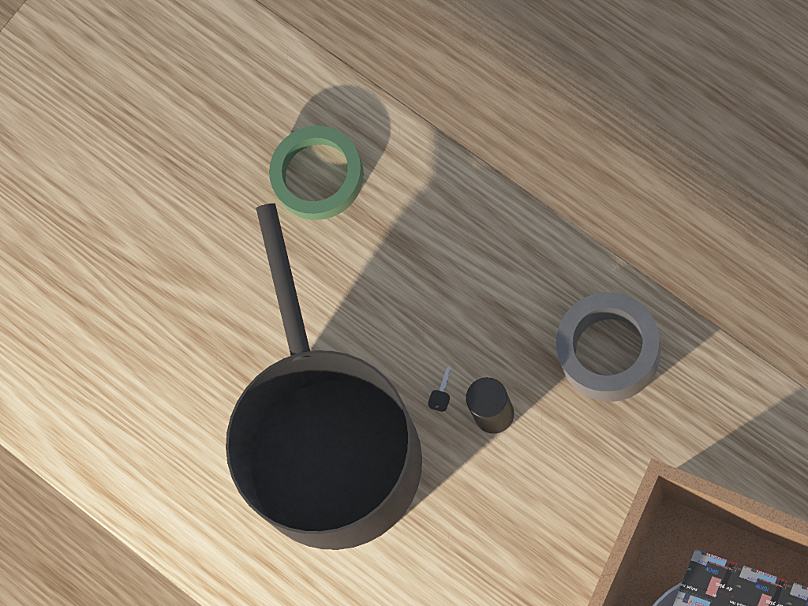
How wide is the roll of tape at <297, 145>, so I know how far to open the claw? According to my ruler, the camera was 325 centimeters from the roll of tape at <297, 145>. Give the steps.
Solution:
Depth = 325.0 cm (from the question)
Opposite edges: (276, 193), (357, 152)
Span in the image = sqrt((357 - 276)^2 + (193 - 152)^2) = 91 px
Focal length ≈ 2500 px
True span = depth * span in the image / focal length = 325.0 * 91 / 2500 = 11.8 cm
